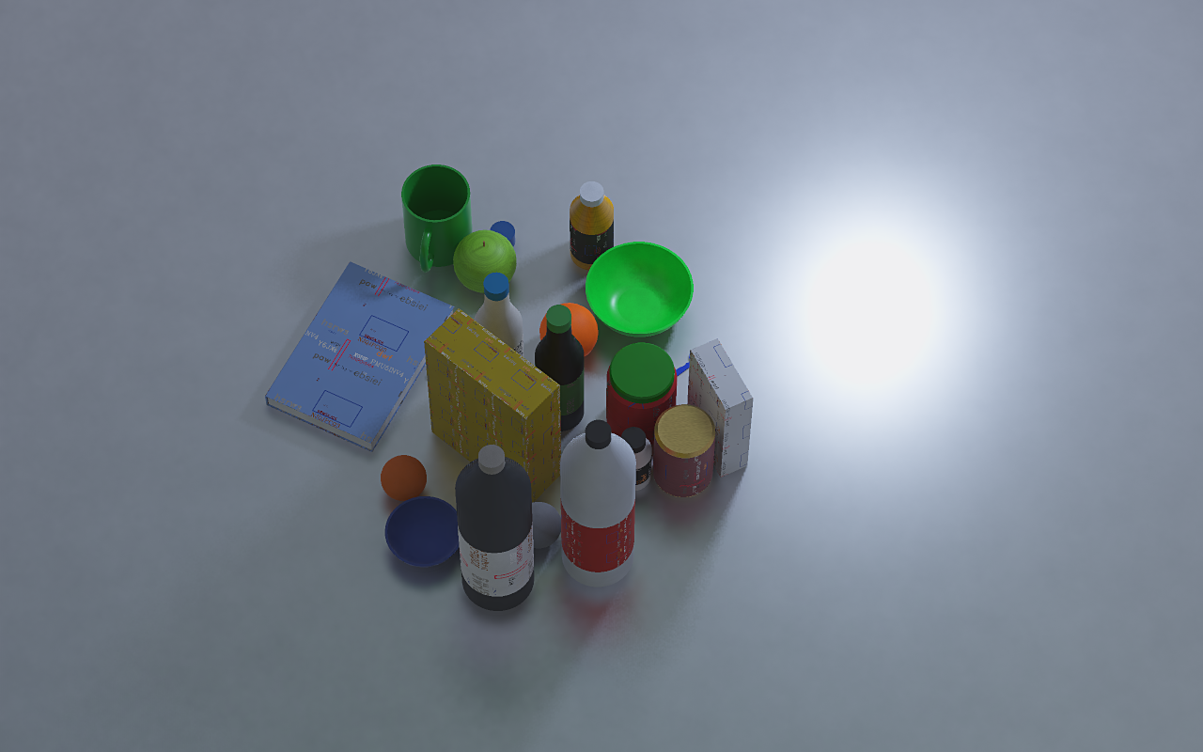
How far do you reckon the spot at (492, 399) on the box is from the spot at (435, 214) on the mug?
0.45 m
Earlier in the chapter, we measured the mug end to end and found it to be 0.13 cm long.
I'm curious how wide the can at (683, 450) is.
0.07 m
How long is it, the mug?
About 0.13 m, going by the photo. Is 0.13 cm a typo?
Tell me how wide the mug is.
0.09 m
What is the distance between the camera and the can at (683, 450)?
3.96 m
